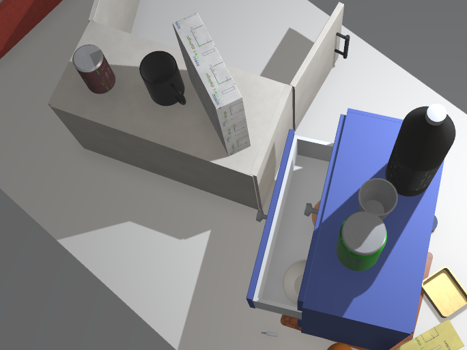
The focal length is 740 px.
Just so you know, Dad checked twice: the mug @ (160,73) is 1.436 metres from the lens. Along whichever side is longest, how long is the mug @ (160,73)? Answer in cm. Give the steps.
Distance ~ 143.6 cm, as given
Edge pixels: (153, 52), (170, 104)
Apparent size = sqrt((170 - 153)**2 + (104 - 52)**2) = 55 px
Actual size = distance * apparent size / focal length = 143.6 * 55 / 740 = 10.7 cm
